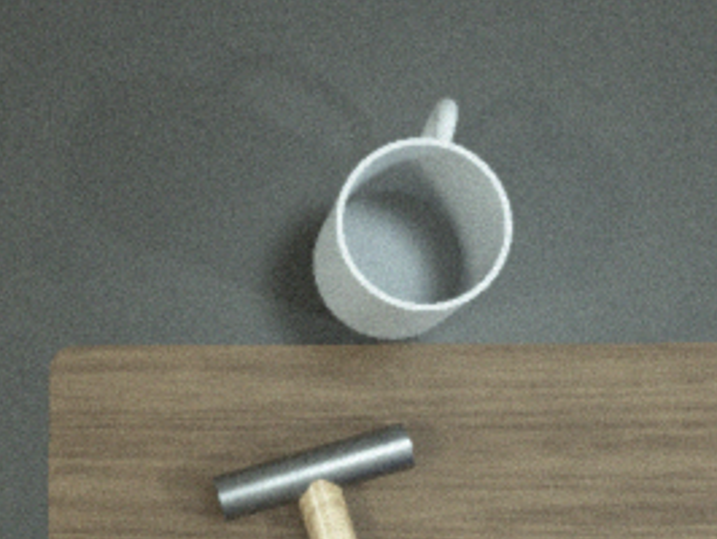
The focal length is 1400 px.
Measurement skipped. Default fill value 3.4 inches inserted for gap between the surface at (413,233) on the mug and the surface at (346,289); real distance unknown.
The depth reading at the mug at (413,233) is 32.7 inches.
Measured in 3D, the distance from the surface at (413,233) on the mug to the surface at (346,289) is 3.7 inches.
